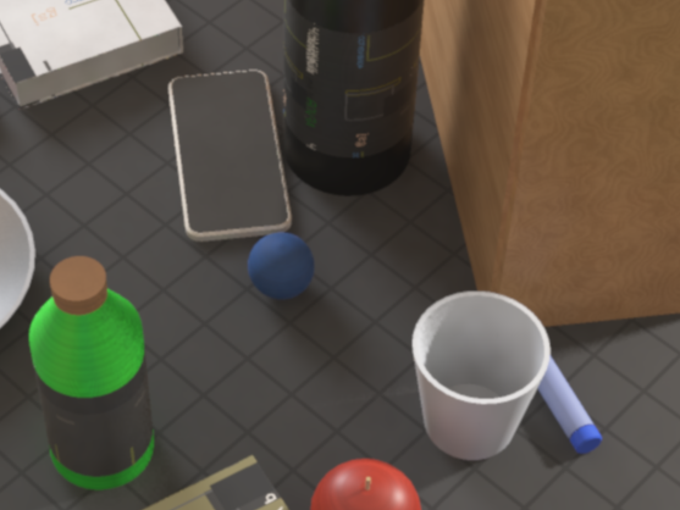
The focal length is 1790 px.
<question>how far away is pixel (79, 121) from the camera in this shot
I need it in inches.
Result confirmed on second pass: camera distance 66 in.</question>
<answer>66 in</answer>
